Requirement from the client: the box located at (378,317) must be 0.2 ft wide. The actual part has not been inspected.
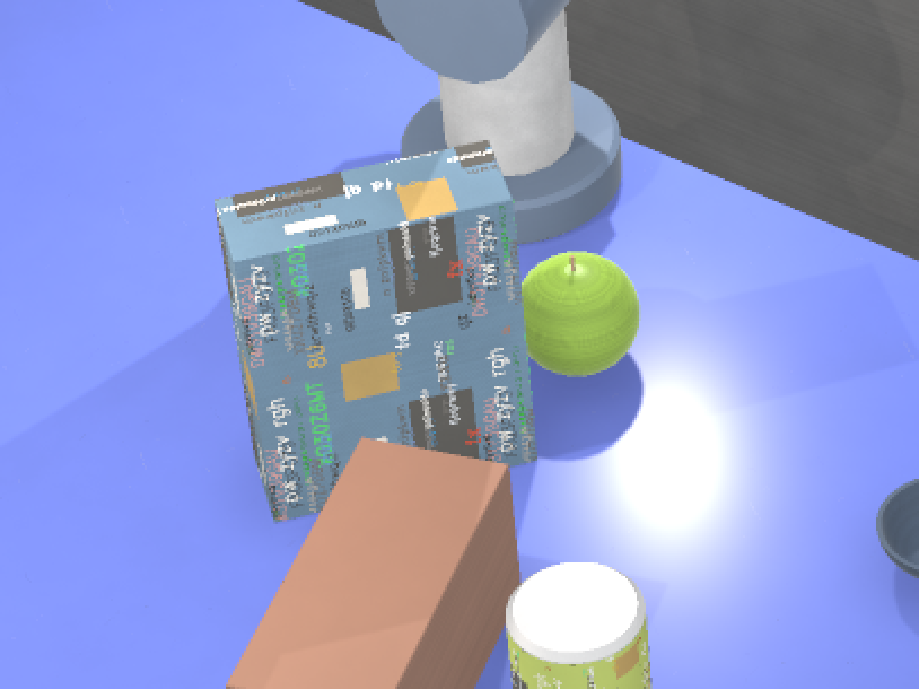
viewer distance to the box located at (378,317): 7.1 ft
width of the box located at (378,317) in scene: 0.5 ft
